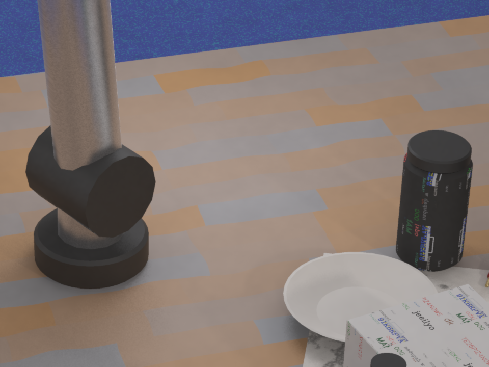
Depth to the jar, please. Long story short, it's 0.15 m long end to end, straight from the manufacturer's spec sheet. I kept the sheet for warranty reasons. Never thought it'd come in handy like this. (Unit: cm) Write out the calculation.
Real size = 15.0 cm (as stated)
Opposite edges: (428, 271), (441, 130)
Size in pixels = √((441 - 428)² + (271 - 130)²) = 142 px
Focal length ≈ 1890 px
Distance from the camera = focal length · real size / size in pixels = 1890 · 15.0 / 142 = 199.6 cm
